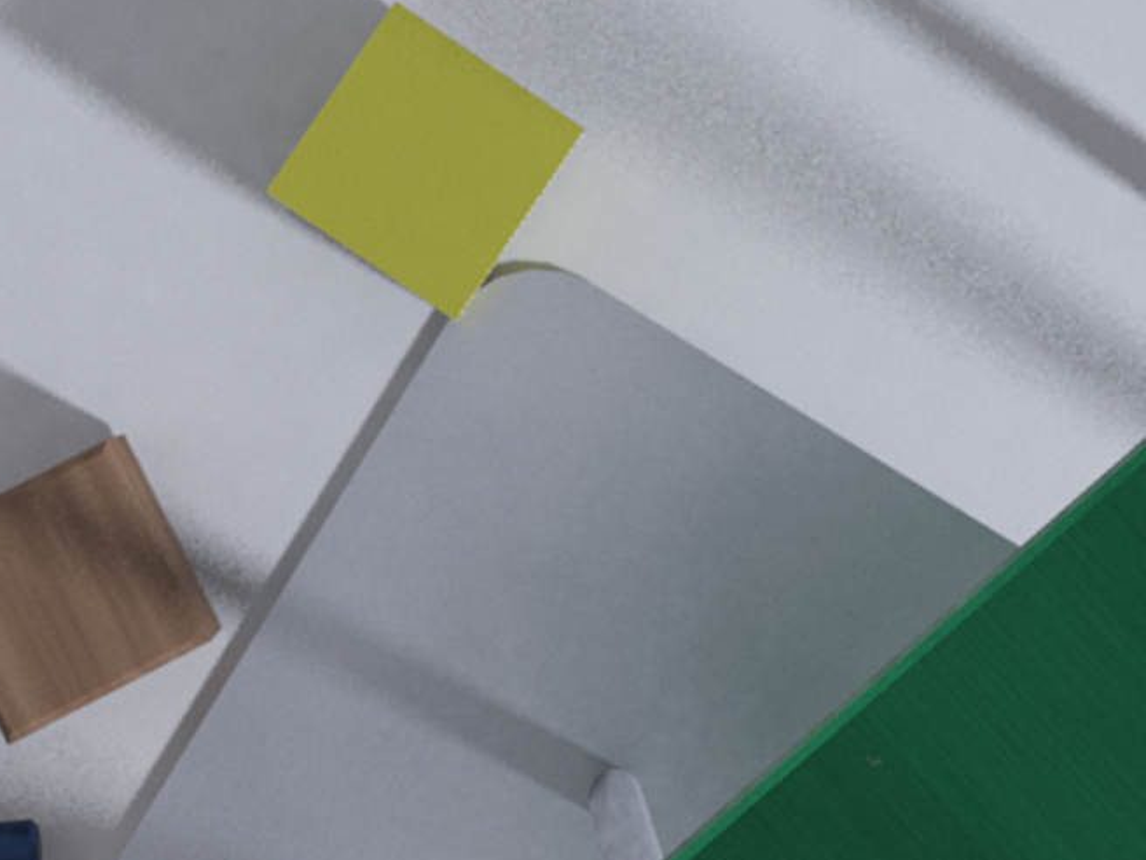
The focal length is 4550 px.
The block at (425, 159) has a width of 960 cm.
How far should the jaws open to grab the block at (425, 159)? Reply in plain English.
I think there's been a mix-up: it looks like 3.3 cm, not 960 cm.

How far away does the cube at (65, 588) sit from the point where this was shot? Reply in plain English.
64.3 cm.

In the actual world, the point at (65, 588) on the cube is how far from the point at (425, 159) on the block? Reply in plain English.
Straight line: 7.9 cm.

